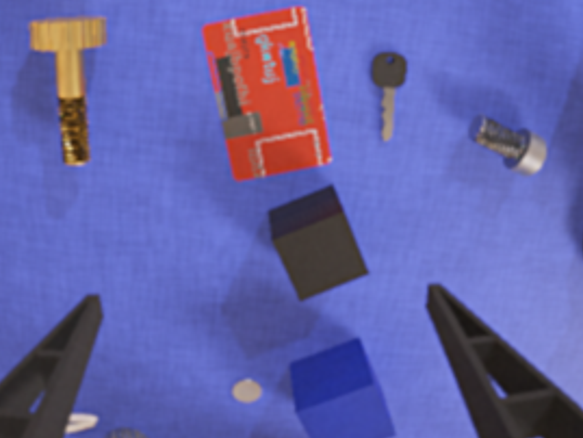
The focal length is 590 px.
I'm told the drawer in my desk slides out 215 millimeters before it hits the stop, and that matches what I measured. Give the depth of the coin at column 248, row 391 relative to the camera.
377 millimeters.
